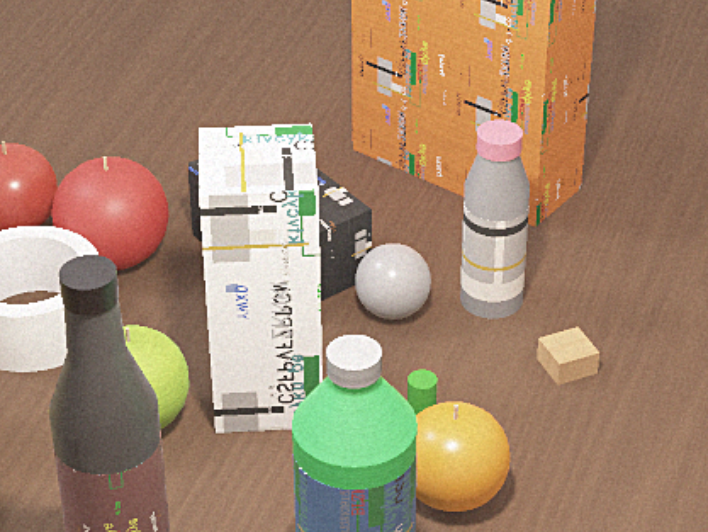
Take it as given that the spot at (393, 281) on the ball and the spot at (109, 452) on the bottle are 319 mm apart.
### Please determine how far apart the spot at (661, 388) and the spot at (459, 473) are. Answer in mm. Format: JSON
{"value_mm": 197}

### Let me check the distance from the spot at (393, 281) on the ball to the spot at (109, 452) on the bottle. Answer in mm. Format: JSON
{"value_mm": 319}

